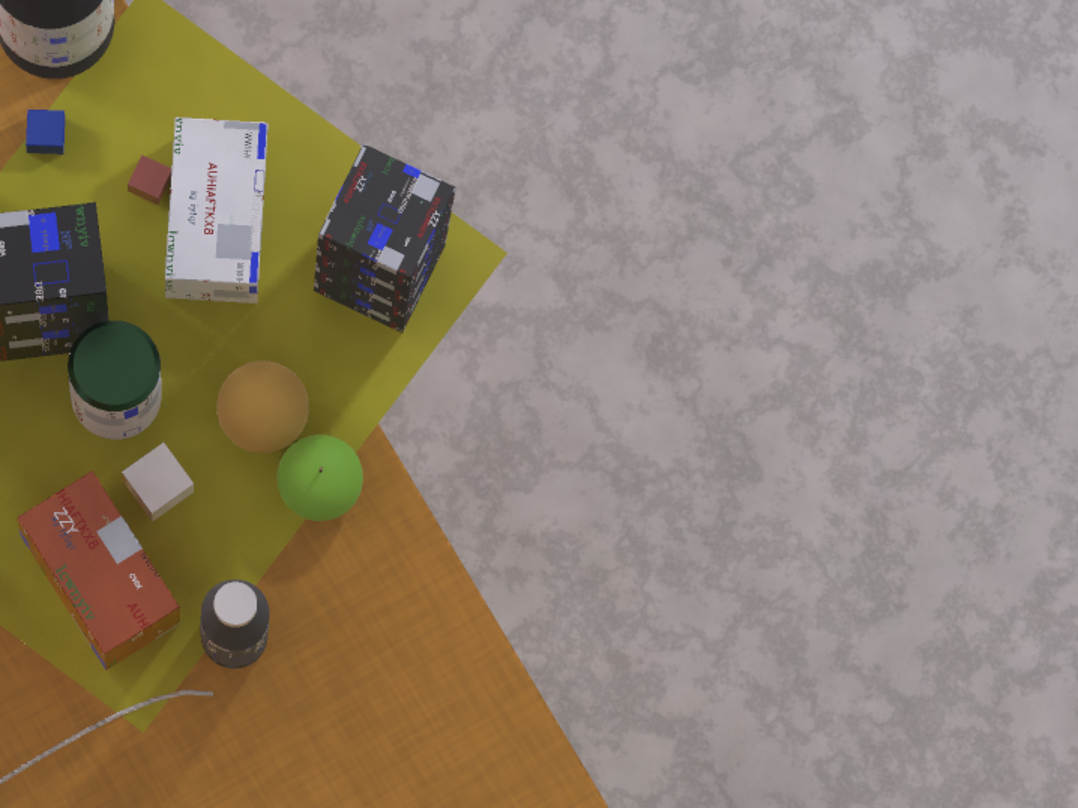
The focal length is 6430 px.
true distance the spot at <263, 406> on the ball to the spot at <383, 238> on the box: 0.6 ft.
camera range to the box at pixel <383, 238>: 14.8 ft.
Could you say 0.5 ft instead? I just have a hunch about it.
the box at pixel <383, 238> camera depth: 14.8 ft.
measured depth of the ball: 15.1 ft.
